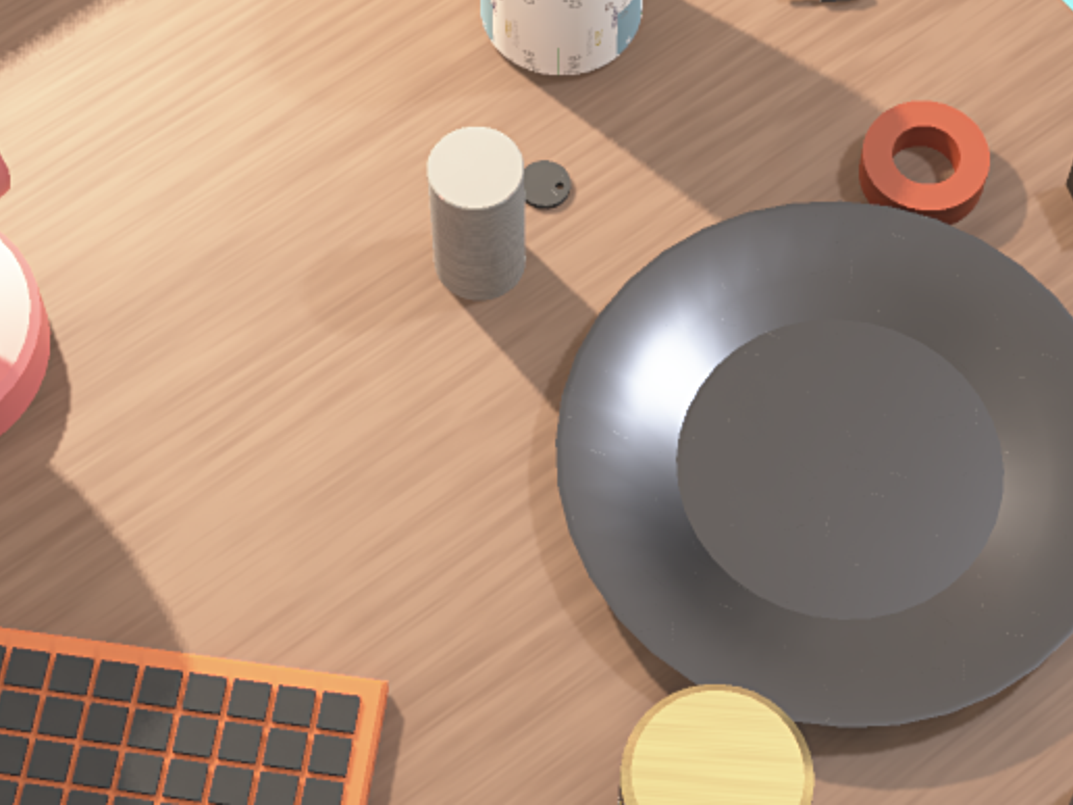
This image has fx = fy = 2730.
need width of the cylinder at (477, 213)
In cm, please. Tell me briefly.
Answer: The cylinder at (477, 213): about 4 cm.
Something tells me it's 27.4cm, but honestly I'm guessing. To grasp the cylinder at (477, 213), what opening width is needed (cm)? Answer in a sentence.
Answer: That'd be about 4 cm.
